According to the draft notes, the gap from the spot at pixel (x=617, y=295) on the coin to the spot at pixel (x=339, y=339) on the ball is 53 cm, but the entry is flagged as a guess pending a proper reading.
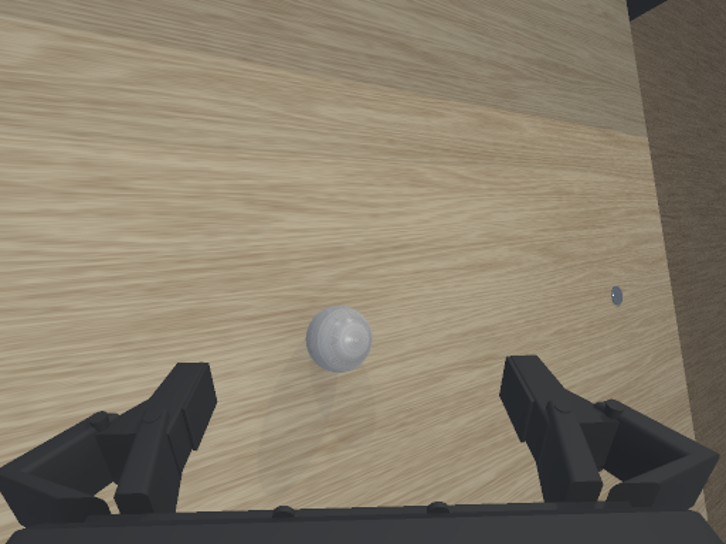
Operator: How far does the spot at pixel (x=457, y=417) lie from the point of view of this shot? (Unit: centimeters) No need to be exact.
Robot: Approximately 32 cm.
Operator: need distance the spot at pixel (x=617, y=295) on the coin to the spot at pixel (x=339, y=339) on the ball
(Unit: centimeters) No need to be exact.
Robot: My estimate is 38 cm.
